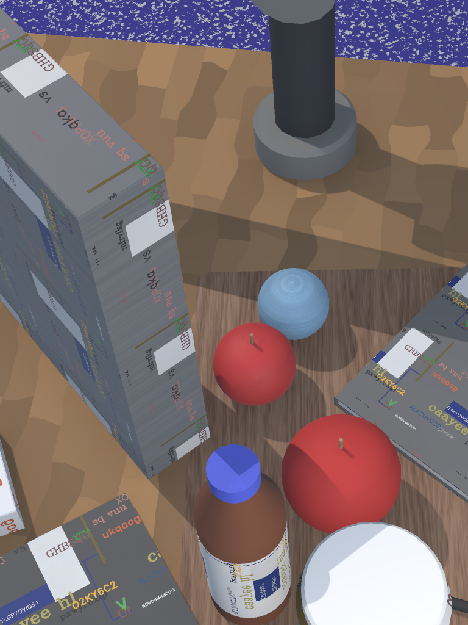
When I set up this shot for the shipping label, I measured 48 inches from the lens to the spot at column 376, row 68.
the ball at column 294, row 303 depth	39.2 inches
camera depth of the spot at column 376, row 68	48 inches
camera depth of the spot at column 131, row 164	28.7 inches
